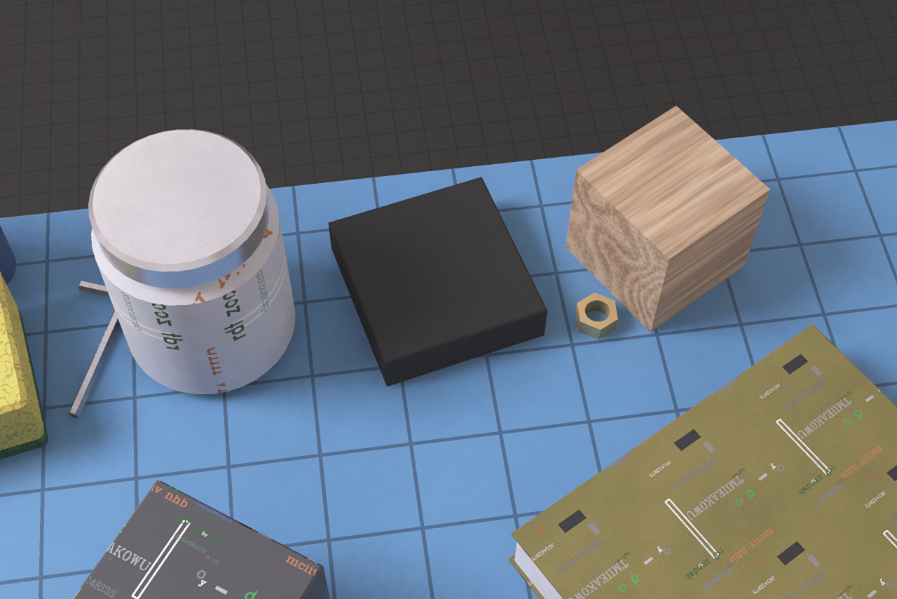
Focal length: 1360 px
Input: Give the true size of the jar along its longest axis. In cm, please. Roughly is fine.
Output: It's about 11 centimeters long.
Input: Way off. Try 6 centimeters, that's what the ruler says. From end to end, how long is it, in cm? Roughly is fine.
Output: 6 centimeters.
